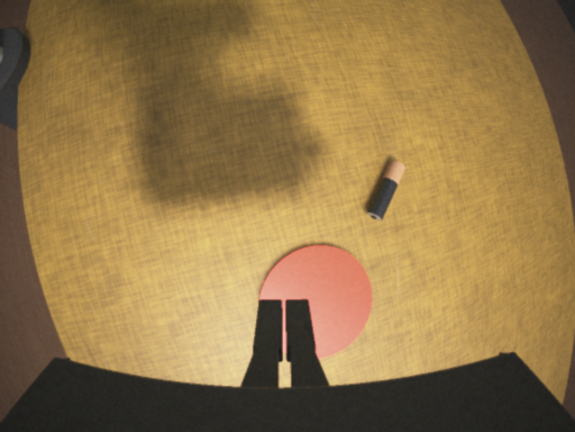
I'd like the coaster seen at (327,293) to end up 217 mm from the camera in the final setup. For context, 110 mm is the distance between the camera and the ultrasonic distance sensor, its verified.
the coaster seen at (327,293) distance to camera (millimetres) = 219
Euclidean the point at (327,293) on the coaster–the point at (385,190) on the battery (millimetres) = 92
